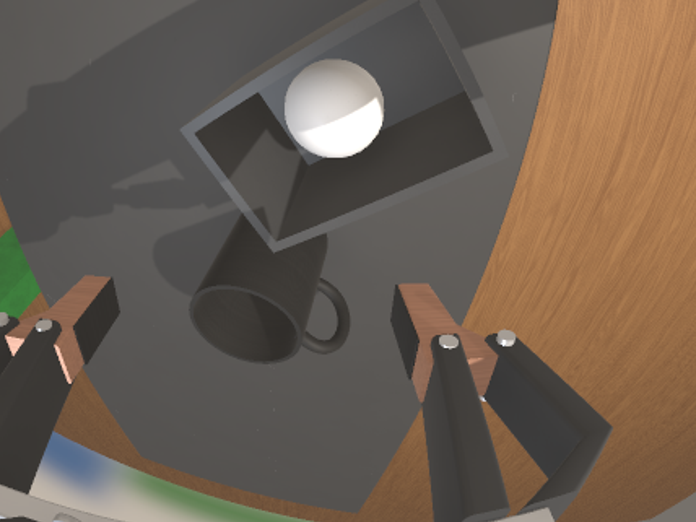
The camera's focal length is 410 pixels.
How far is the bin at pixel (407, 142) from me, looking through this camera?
Around 22.2 centimetres
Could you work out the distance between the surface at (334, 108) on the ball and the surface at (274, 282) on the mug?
Around 10.8 centimetres
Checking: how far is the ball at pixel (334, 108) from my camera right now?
Around 19.6 centimetres
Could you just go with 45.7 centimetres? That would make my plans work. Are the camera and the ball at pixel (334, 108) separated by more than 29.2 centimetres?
Nope
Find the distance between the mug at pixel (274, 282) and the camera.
Around 24.5 centimetres
